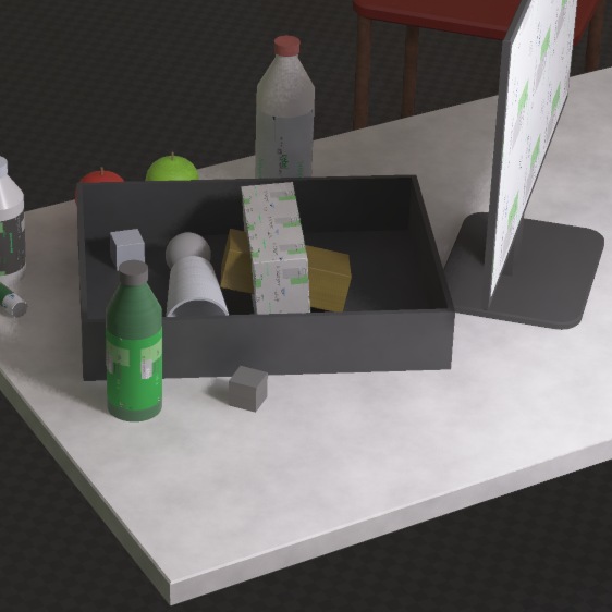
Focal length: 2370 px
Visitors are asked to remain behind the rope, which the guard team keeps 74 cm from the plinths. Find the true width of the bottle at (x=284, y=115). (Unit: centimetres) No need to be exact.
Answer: The bottle at (x=284, y=115): about 7 cm.
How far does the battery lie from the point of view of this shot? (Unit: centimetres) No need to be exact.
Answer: Estimated at 265 cm.
